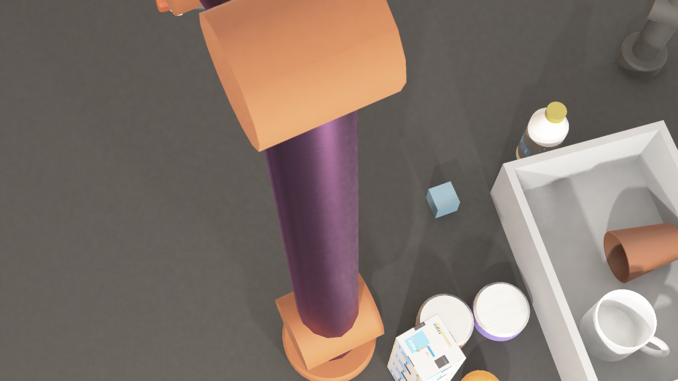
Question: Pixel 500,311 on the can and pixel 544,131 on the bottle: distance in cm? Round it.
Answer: Approx. 28cm.

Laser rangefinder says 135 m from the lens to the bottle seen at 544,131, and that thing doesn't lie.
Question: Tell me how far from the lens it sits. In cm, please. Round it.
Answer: About 135cm, going by the photo. Is 135 m a typo?

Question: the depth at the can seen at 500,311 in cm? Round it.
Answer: Approx. 134cm.

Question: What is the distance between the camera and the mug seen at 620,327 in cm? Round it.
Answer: Approx. 136cm.

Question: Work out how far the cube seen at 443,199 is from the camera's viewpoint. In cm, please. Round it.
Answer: Approx. 141cm.

